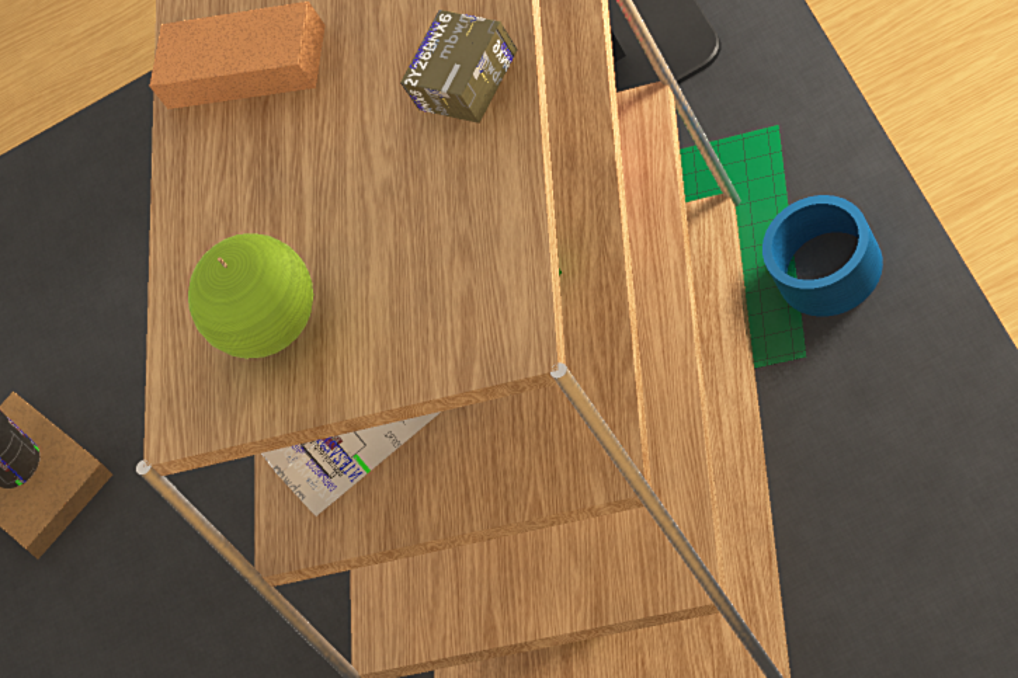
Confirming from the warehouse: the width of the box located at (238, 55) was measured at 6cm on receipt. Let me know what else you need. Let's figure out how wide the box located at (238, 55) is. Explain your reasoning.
Actual size ≈ 6.0 cm (as stated)
Answer: 6.0 cm
